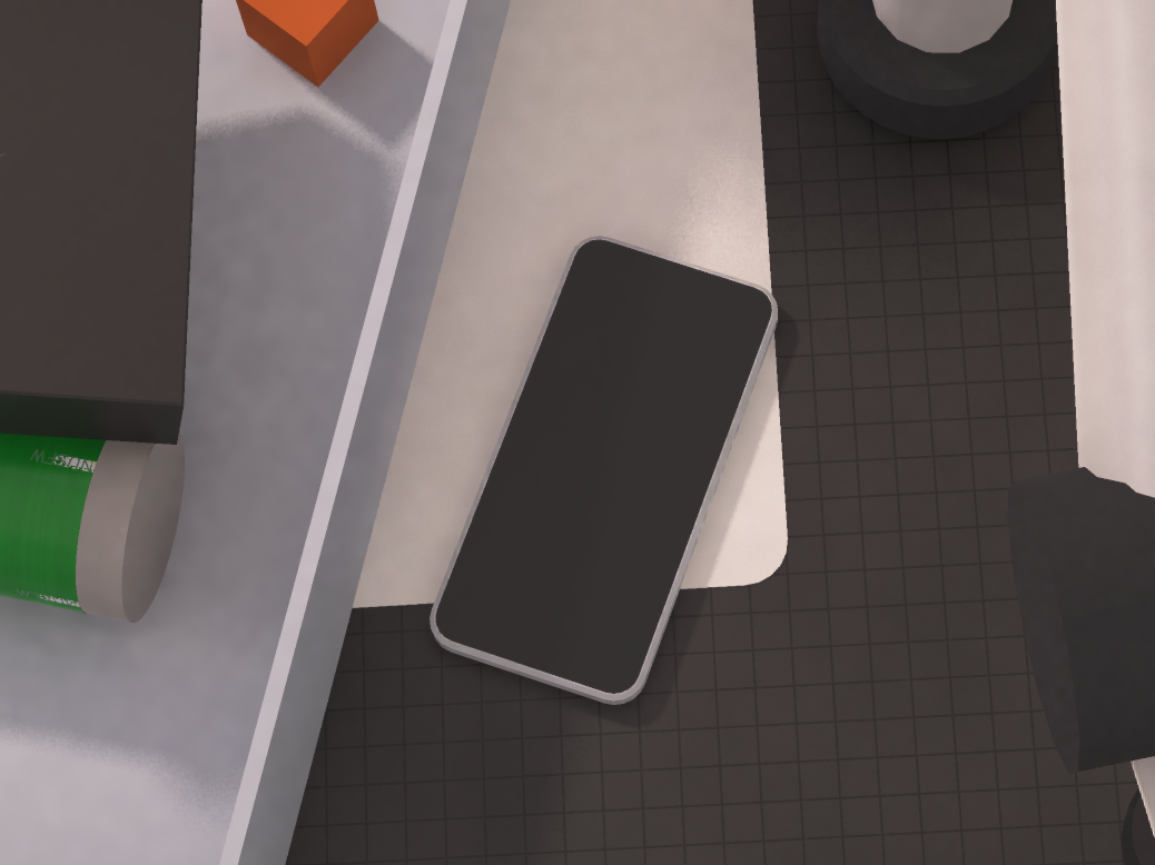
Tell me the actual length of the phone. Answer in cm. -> 15.2
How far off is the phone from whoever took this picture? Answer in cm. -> 114.6
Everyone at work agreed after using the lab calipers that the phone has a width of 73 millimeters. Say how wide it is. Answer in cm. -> 7.3
